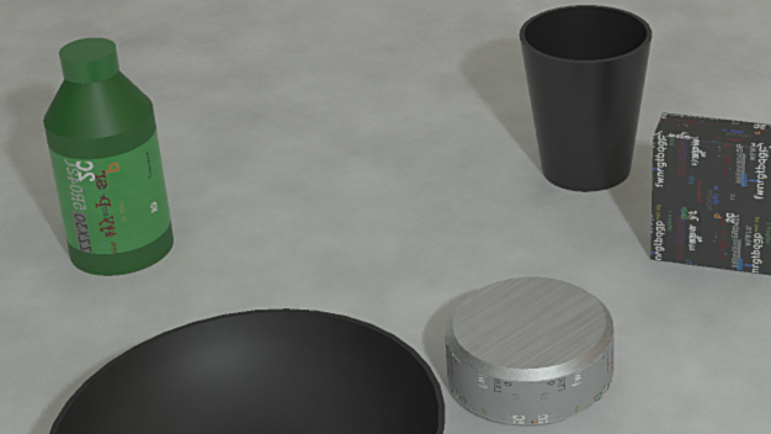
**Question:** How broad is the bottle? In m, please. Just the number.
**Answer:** 0.057

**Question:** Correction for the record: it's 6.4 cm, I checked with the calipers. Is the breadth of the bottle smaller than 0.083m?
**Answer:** yes

